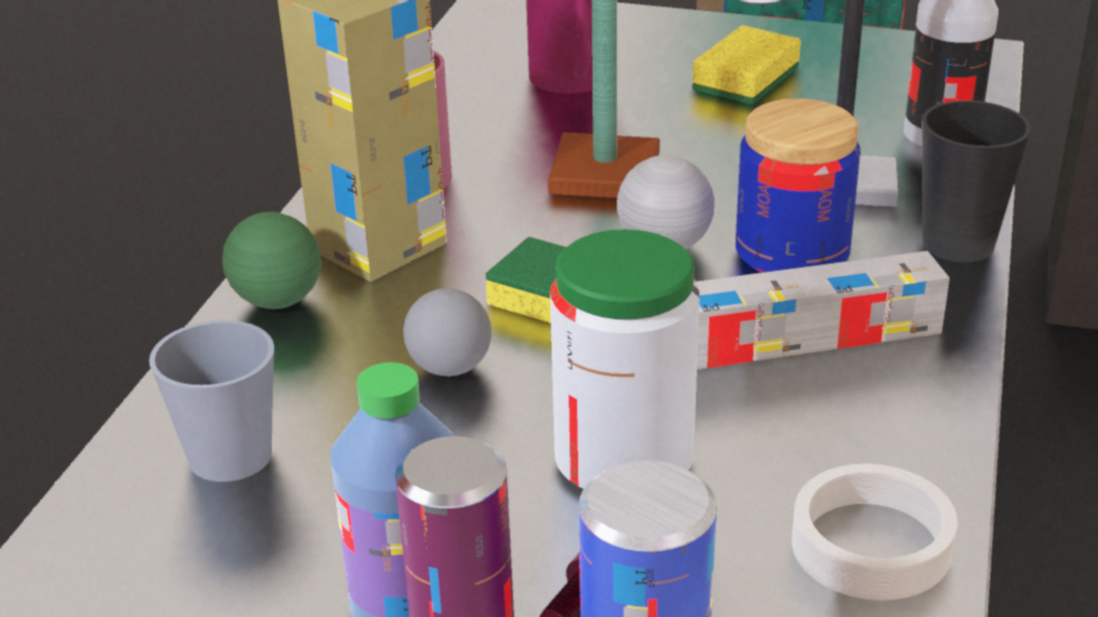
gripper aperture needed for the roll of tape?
about 8.9 cm
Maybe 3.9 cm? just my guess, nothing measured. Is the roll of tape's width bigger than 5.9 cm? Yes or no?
yes
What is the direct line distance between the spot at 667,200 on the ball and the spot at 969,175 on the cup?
about 21.5 cm
